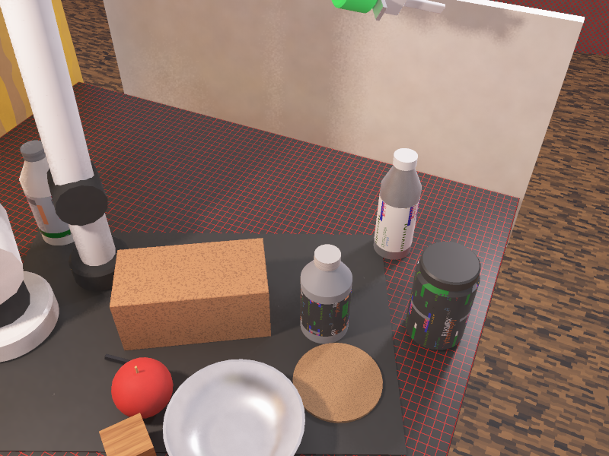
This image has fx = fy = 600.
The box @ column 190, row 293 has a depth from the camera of 68.4 cm.
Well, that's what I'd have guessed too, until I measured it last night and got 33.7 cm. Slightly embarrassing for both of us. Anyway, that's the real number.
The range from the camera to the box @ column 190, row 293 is 33.7 cm.
